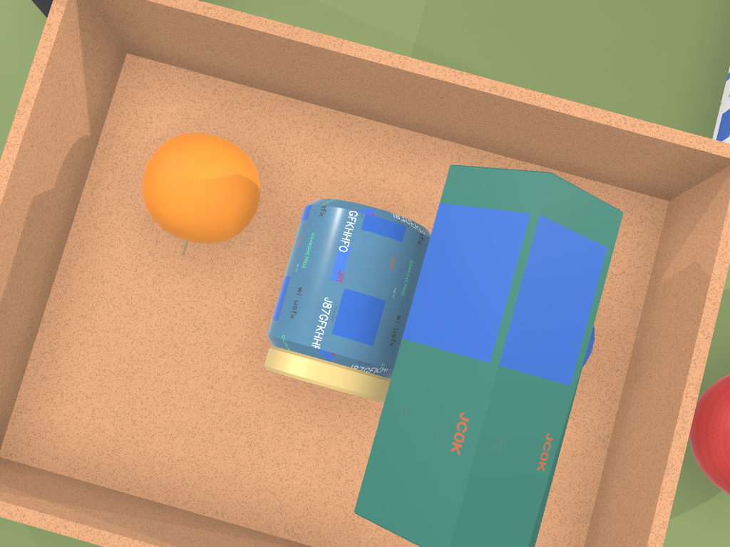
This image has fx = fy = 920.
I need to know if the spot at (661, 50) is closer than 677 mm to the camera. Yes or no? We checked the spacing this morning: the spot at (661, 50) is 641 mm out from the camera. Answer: yes
